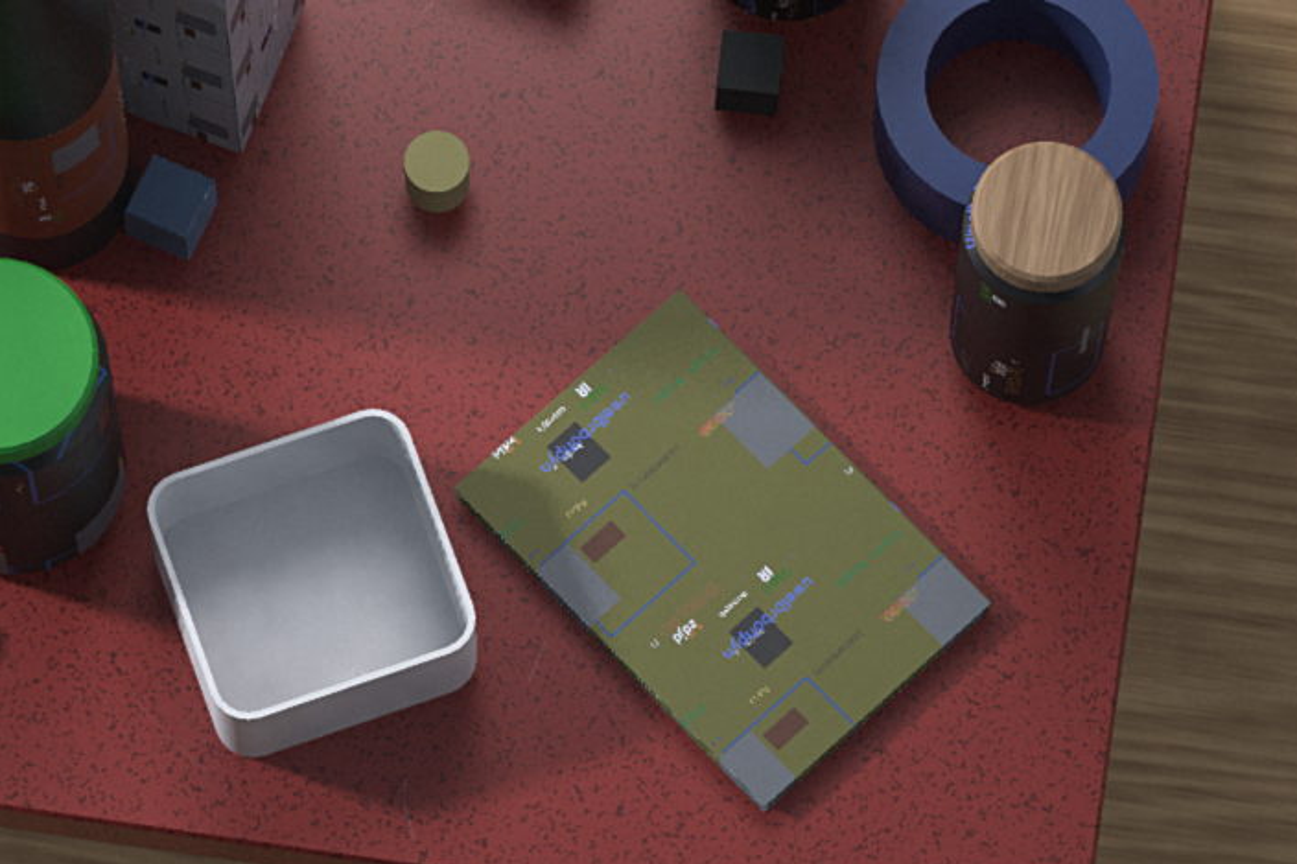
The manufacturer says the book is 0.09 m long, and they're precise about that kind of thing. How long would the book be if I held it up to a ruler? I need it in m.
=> 0.09 m.
